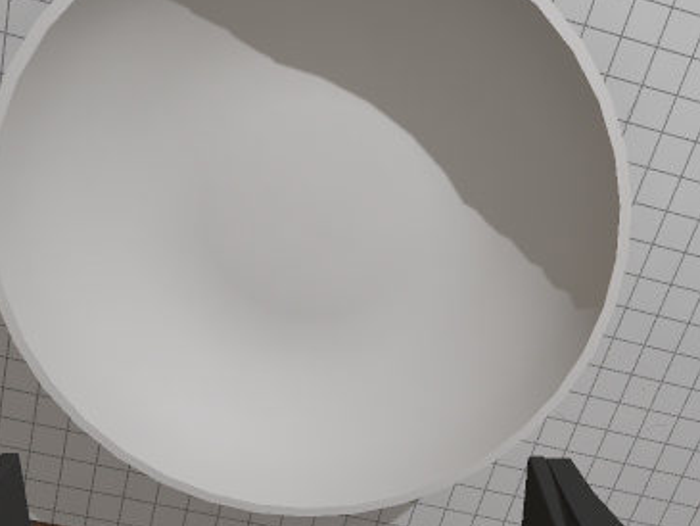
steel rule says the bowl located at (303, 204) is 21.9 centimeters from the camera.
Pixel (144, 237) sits 21.9 centimeters from the camera.
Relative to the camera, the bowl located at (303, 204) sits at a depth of 21.9 centimeters.
